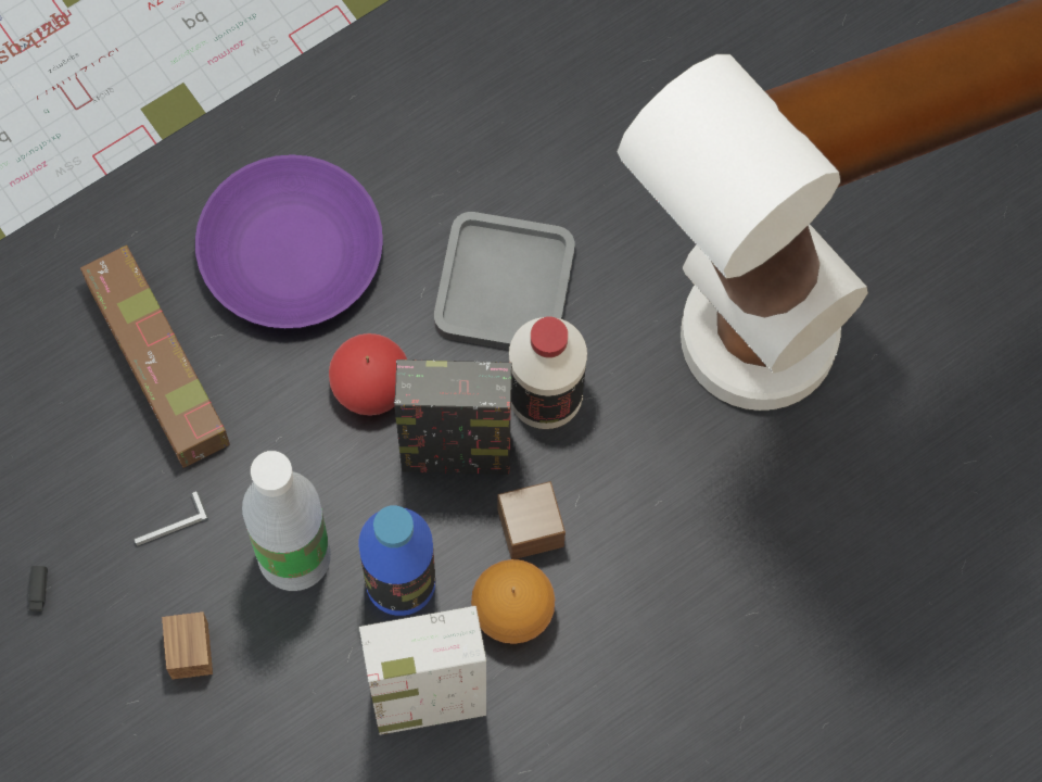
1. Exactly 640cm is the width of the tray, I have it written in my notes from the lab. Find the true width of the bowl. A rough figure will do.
Roughly 16cm.
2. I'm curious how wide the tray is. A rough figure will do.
640cm can't be right. It looks like about 11cm.
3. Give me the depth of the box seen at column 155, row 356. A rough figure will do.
206cm or so.
